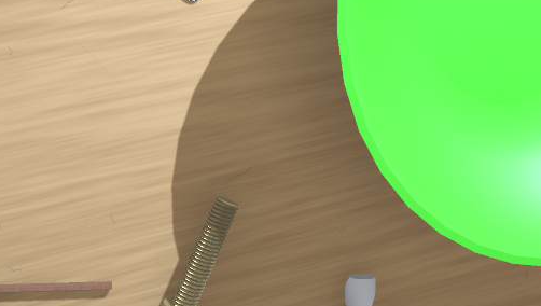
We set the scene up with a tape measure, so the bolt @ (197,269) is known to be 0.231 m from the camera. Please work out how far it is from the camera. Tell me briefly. 0.231 m.
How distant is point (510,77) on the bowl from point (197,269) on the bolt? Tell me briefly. It comes to 0.15 m.
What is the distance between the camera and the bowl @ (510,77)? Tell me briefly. The depth is 0.263 m.
